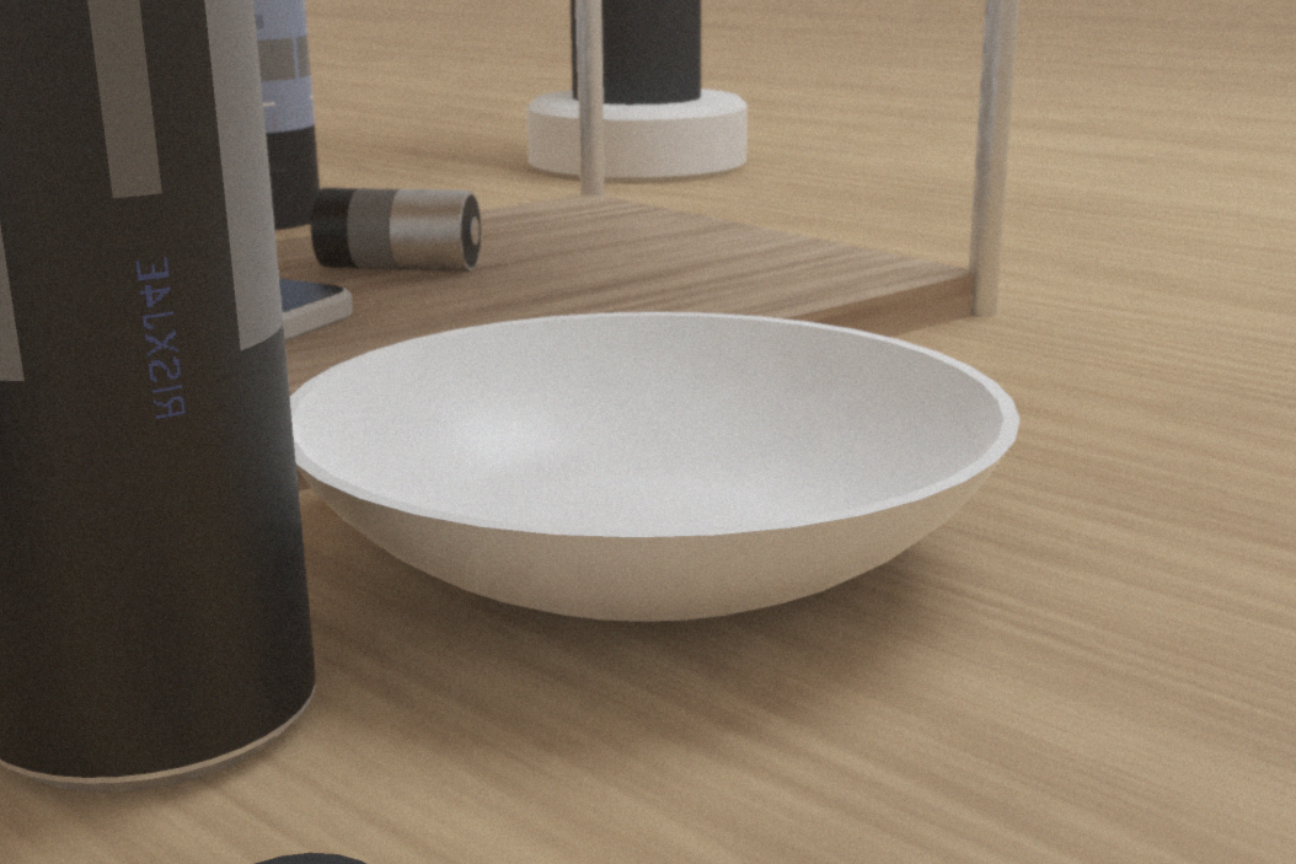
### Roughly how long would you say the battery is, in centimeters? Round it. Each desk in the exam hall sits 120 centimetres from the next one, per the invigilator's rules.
It's about 5 centimetres long.

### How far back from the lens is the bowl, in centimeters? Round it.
36 centimetres, roughly.

